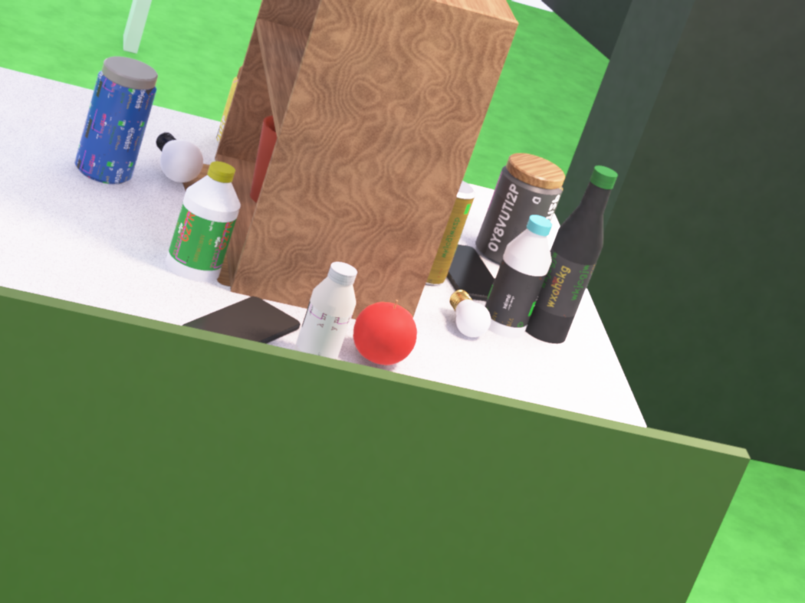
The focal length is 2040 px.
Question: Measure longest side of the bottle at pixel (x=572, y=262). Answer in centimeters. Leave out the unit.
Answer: 24

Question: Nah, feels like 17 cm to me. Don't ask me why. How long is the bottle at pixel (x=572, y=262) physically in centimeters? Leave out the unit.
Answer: 24

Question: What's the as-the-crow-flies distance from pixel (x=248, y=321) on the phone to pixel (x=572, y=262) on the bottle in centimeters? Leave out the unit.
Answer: 43

